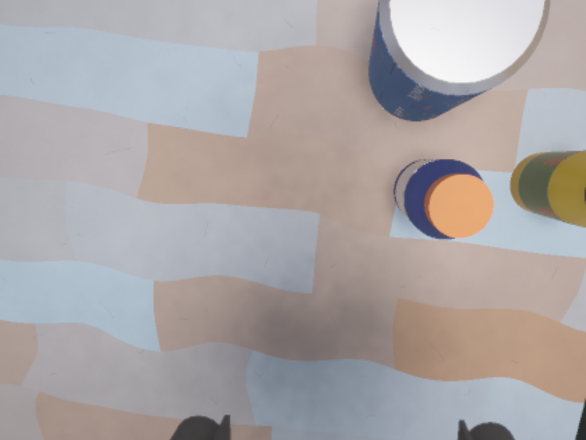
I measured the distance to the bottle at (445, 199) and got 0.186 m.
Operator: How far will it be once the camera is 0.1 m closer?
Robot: That would be 0.086 m.
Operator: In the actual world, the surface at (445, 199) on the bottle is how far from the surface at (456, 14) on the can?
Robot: Straight line: 0.078 m.
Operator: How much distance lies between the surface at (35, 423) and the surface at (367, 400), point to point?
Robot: 0.283 m
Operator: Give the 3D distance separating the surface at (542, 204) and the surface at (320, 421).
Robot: I get 0.237 m.
